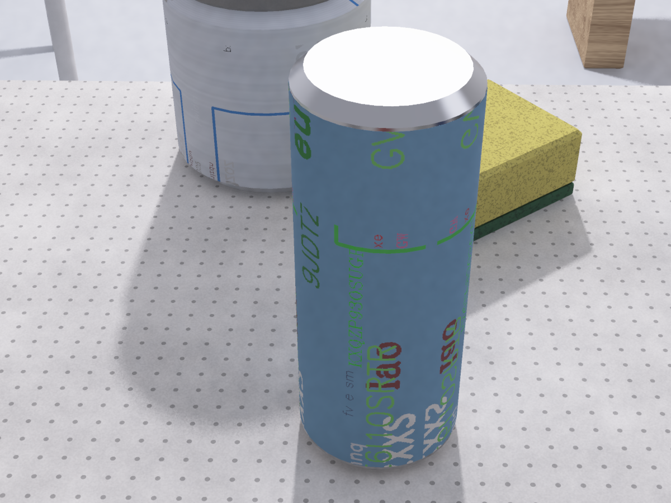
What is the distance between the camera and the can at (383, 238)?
Approx. 283 mm

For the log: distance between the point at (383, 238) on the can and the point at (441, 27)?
Approx. 1832 mm

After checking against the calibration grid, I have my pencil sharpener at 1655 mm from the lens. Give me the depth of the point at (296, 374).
Approx. 379 mm

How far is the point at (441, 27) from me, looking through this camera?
Approx. 2053 mm

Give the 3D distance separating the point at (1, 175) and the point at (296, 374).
Approx. 190 mm

